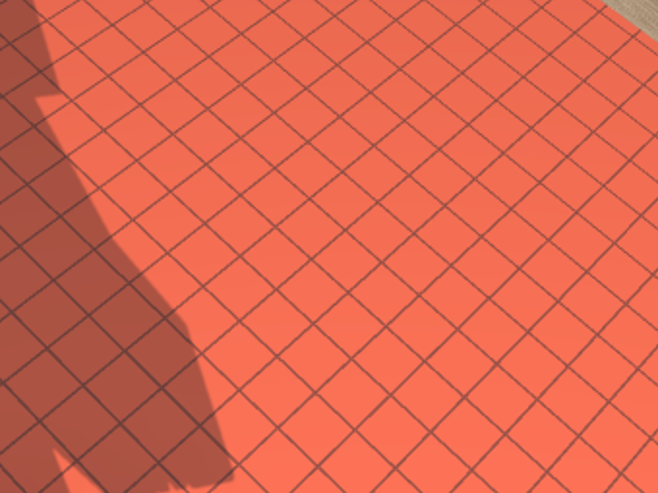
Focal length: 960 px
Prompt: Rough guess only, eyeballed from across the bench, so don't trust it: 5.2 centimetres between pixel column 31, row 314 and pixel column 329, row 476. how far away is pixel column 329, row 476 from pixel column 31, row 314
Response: Just about 6.4 centimetres.

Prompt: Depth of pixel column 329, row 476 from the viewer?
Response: Somewhere near 17.2 centimetres.

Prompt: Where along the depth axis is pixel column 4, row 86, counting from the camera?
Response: 20.3 centimetres or so.

